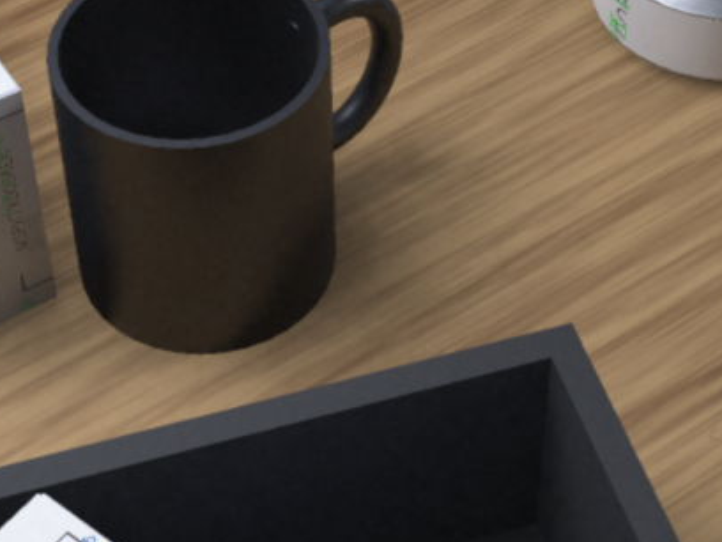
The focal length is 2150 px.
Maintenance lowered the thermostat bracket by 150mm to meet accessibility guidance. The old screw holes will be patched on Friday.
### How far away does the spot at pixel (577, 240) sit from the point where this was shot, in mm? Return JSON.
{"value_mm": 656}

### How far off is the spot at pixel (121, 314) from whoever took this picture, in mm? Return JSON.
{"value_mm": 626}

